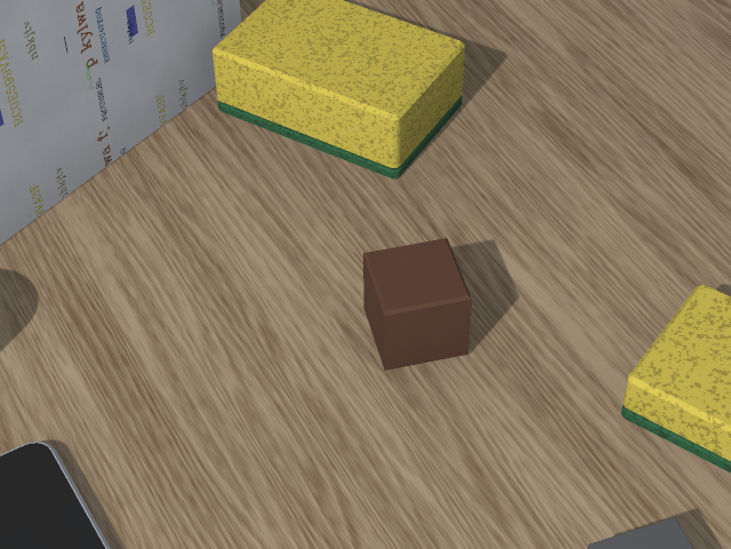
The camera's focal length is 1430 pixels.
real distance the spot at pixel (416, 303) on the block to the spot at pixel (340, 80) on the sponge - 15.2 cm.
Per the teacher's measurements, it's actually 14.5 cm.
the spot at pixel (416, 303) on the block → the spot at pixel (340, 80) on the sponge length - 14.5 cm.
